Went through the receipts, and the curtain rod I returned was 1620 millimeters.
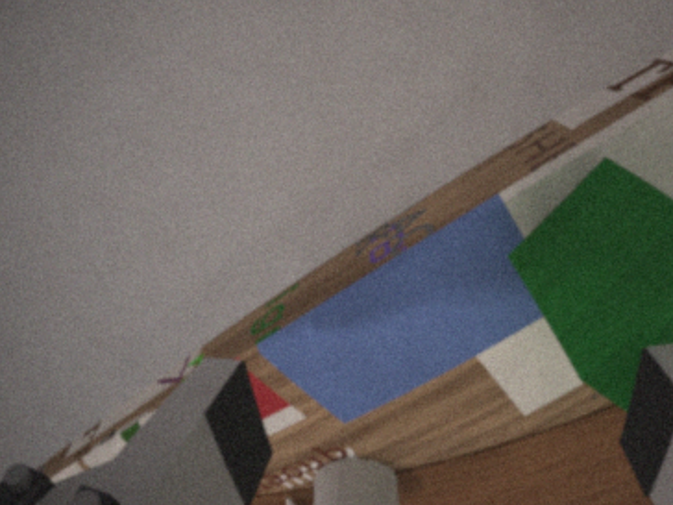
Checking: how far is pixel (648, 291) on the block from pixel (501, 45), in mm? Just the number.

958

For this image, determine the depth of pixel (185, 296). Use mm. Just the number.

1203

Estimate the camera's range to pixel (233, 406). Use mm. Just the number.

68

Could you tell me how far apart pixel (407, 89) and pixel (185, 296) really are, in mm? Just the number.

829

